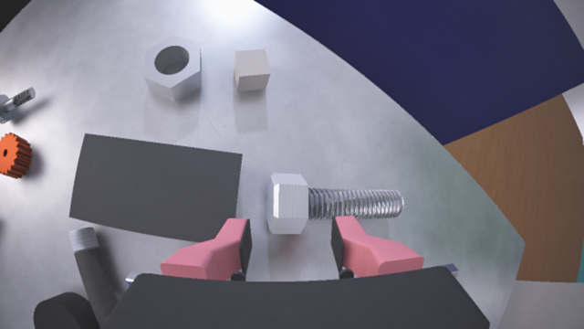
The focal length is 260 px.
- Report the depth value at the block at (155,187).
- 12.4 centimeters
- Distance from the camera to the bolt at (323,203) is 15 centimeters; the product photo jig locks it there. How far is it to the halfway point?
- 7.5 centimeters
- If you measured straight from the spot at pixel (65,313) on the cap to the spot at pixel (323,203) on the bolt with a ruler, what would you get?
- 17.6 centimeters
